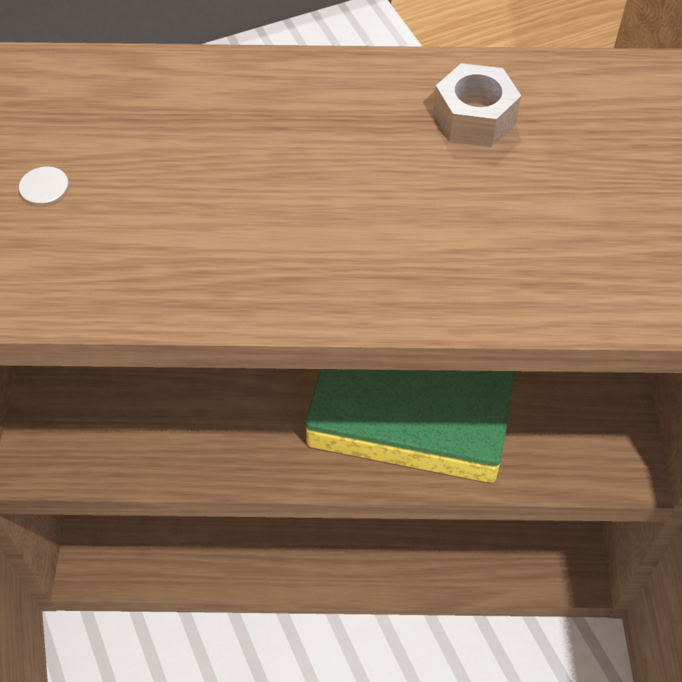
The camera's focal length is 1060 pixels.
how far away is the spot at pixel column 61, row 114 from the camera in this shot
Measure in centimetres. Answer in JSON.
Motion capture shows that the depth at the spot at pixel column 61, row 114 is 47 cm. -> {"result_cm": 47}
